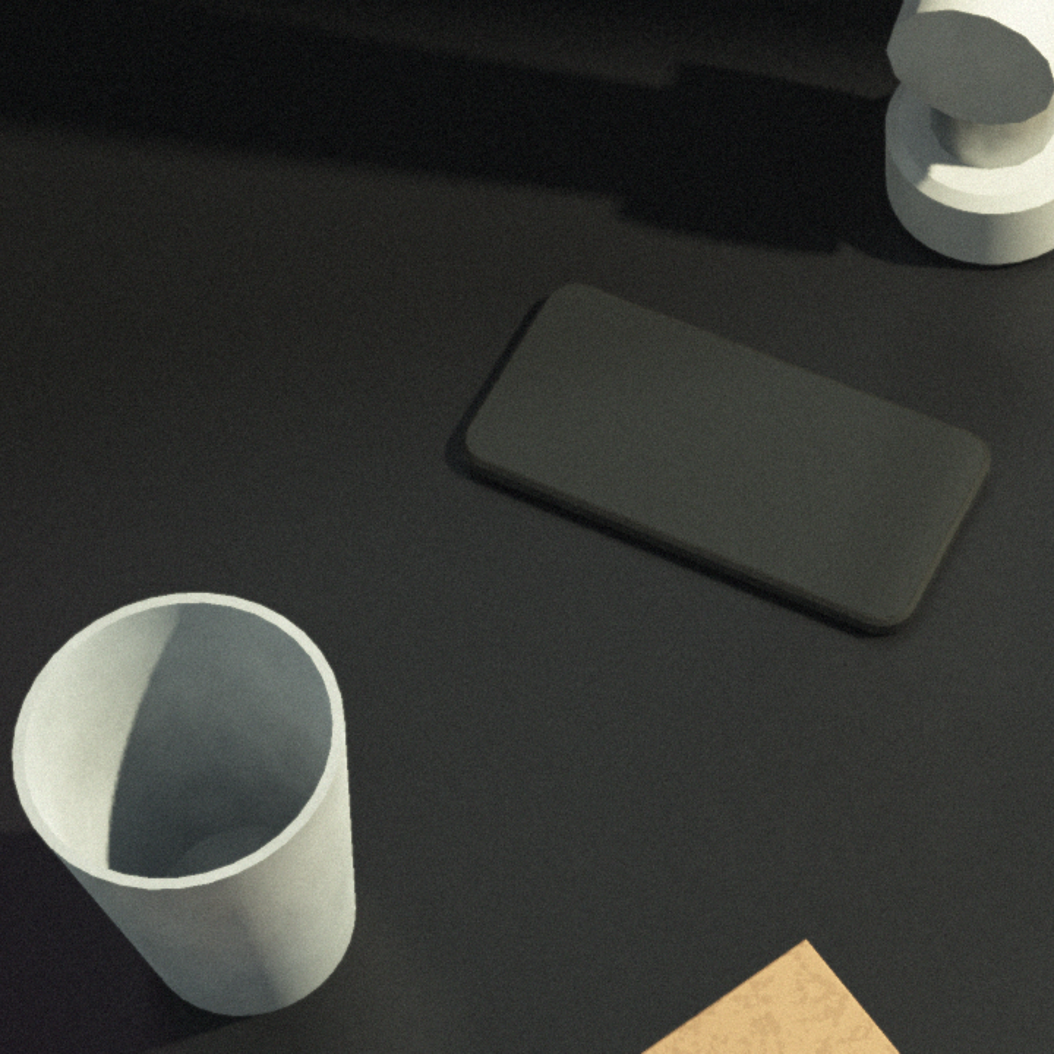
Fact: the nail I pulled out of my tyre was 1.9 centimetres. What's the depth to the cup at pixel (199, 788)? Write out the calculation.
Real span ≈ 8.3 cm
Edge pixels: (93, 898), (339, 689)
Span in the image = sqrt((339 - 93)^2 + (898 - 689)^2) = 323 px
Focal length ≈ 3490 px
Distance = focal length * real span / span in the image = 3490 * 8.3 / 323 = 89.7 cm
